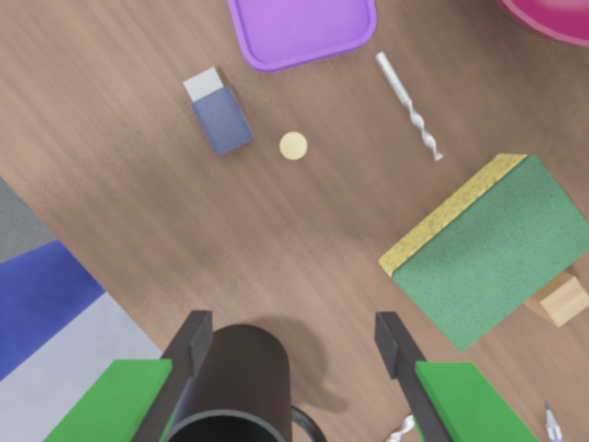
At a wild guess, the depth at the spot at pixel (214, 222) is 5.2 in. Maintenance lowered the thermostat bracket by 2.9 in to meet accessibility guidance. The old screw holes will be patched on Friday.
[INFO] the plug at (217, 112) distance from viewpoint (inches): 9.4
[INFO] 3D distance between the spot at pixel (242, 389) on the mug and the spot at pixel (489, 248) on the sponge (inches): 6.8
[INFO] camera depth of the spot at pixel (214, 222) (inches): 10.6
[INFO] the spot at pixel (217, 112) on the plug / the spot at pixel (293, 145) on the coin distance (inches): 2.1
